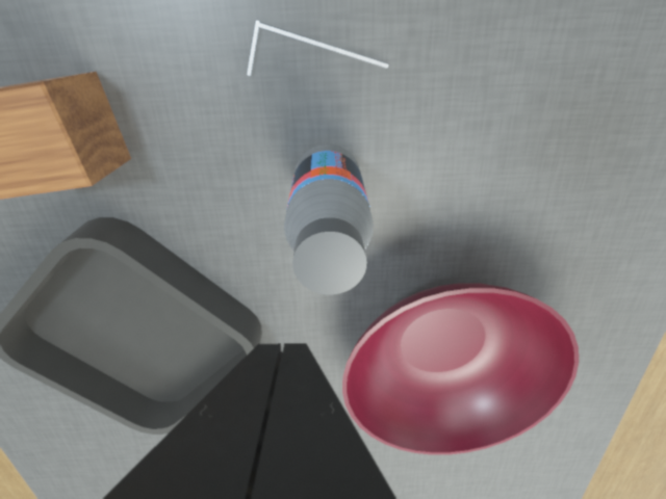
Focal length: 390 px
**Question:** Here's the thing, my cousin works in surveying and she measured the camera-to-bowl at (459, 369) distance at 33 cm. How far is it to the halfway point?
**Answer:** 16.5 cm

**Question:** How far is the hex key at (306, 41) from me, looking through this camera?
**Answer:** ~20.9 cm

